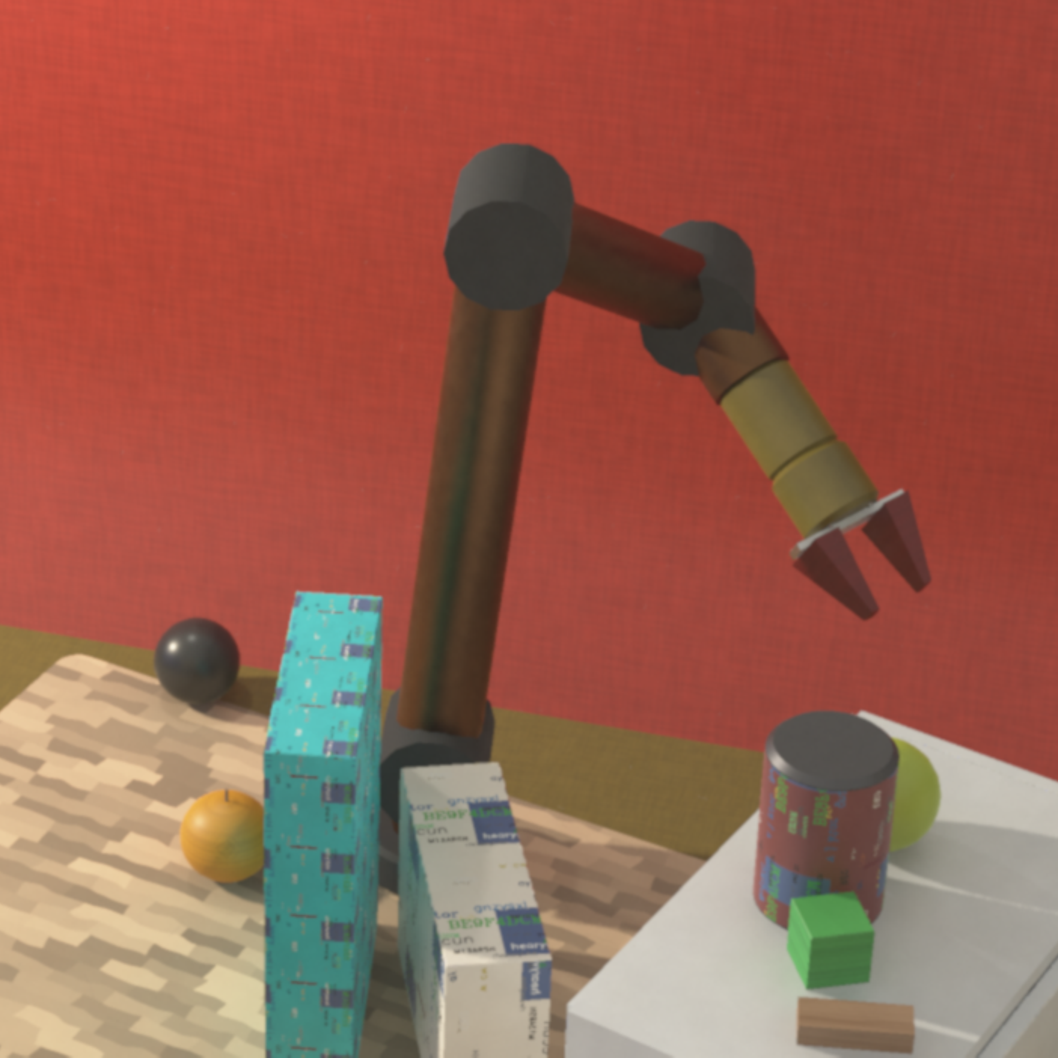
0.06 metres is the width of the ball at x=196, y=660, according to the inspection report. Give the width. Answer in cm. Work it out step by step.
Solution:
Physical size = 6.0 cm (as stated)
No estimate is needed, so the answer is 6.0 cm.
